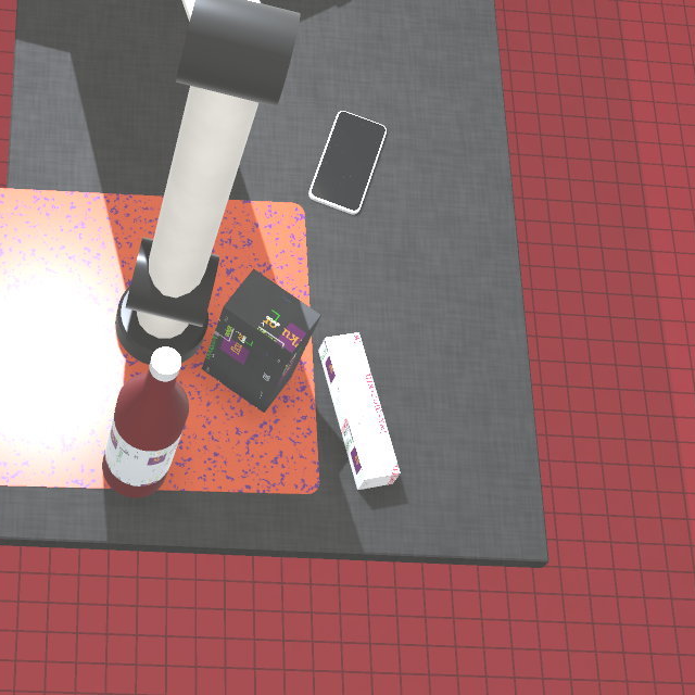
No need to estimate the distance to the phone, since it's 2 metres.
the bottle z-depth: 1.61 metres
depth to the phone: 2 metres
